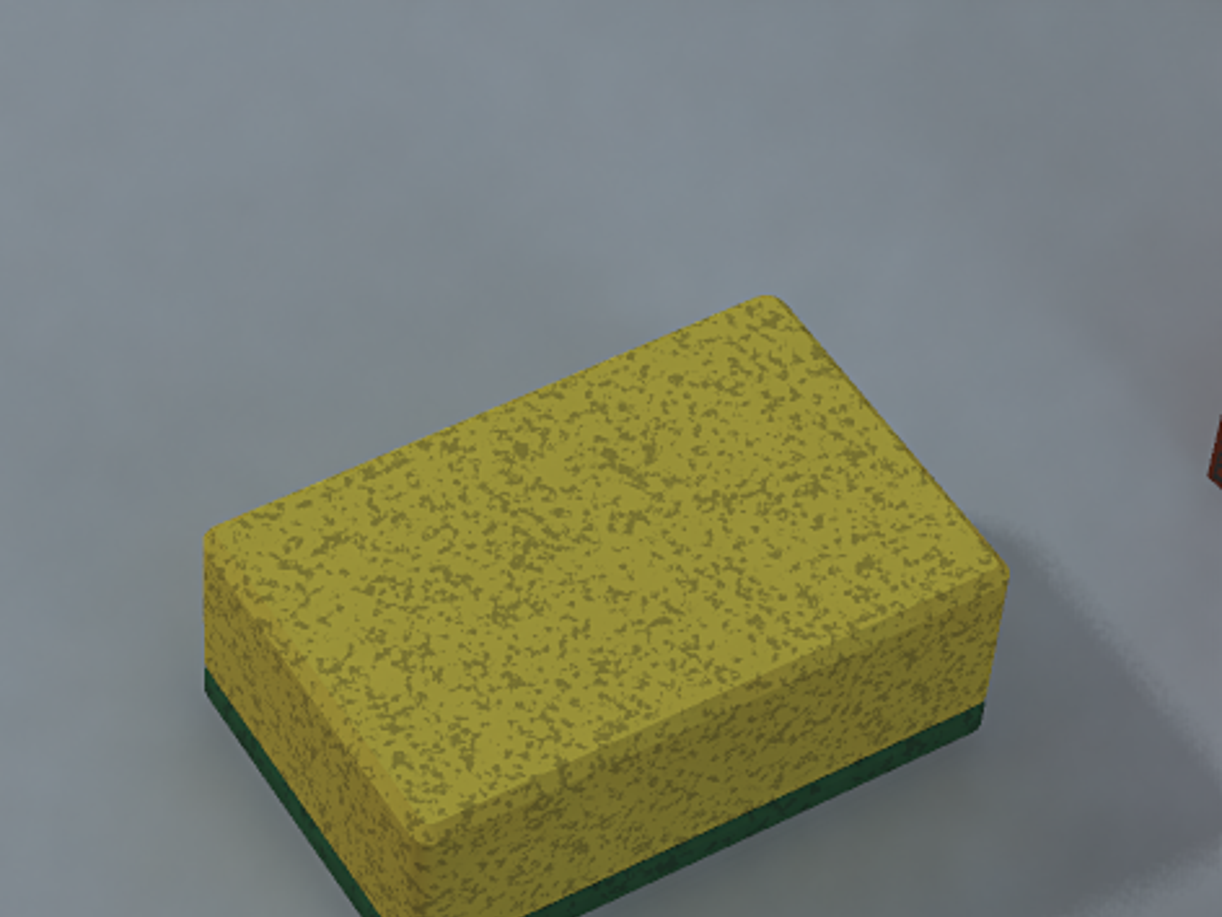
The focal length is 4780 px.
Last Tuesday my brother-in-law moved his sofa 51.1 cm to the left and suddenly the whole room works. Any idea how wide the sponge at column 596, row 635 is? 7.4 cm
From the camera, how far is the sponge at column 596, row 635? 69.4 cm
